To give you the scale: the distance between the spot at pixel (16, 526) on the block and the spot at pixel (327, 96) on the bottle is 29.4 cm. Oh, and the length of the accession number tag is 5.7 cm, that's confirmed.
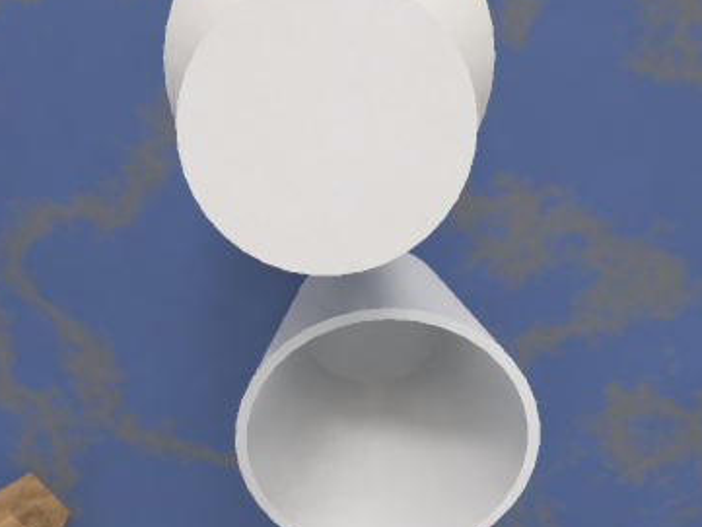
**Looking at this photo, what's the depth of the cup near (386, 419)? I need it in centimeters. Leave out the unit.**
28.7

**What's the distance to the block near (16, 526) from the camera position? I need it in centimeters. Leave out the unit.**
30.2

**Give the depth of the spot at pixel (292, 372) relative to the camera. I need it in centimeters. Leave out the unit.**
27.6

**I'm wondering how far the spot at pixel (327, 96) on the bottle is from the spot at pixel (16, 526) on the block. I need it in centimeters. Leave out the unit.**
29.4

